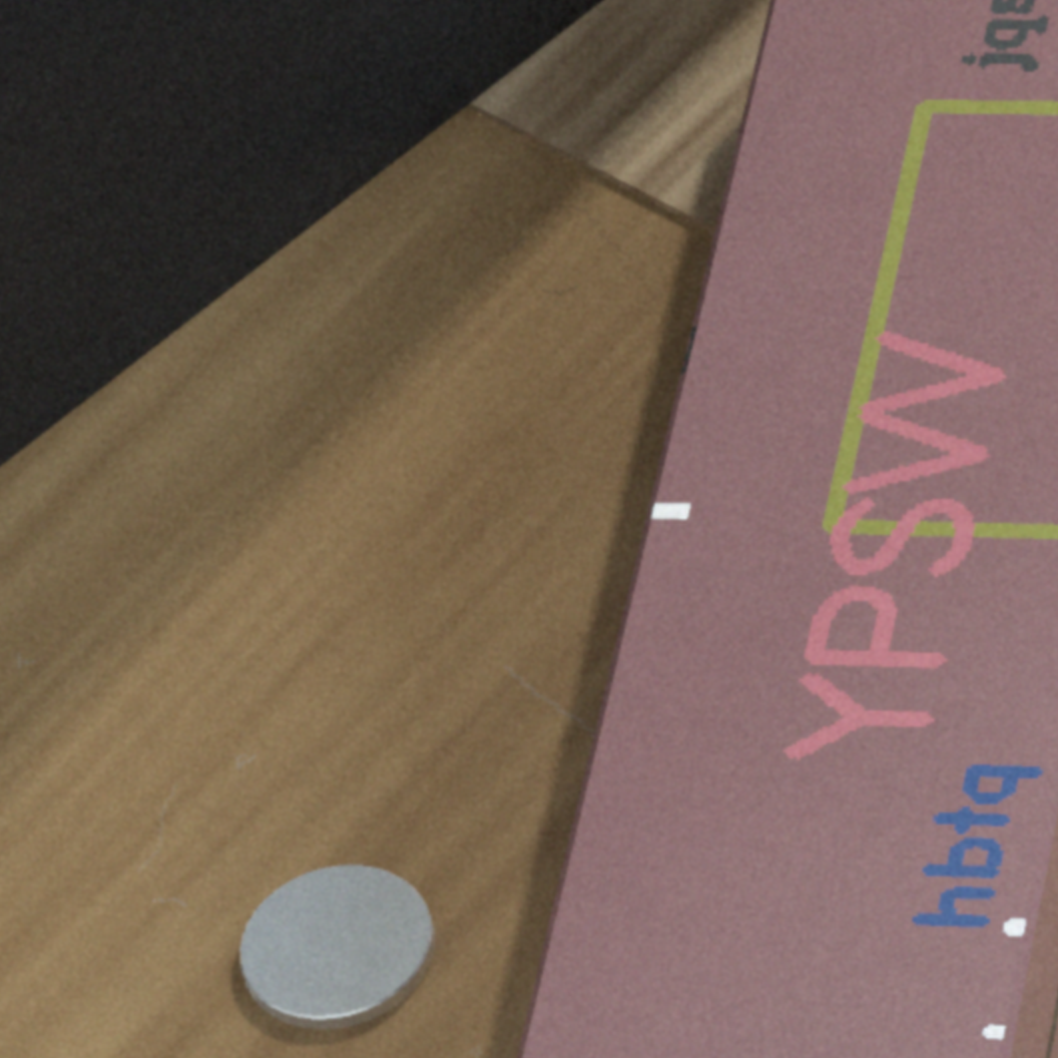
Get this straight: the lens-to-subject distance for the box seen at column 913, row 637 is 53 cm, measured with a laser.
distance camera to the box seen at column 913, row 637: 53 cm
